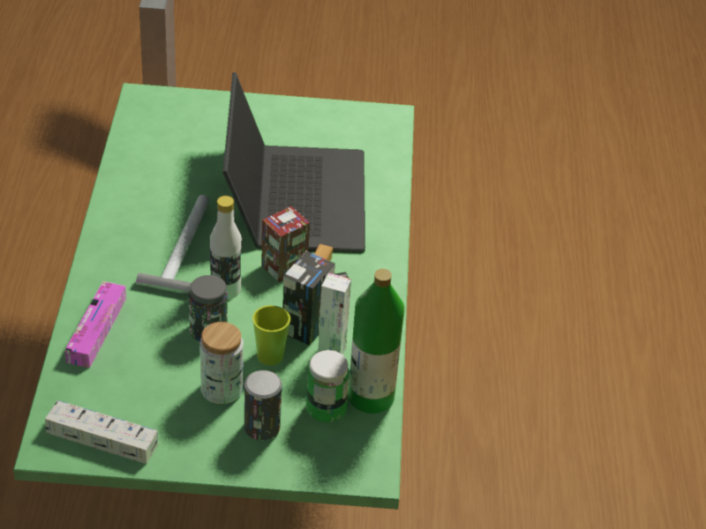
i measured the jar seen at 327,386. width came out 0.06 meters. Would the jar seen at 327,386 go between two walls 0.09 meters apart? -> yes
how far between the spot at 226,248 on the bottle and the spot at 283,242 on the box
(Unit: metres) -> 0.11
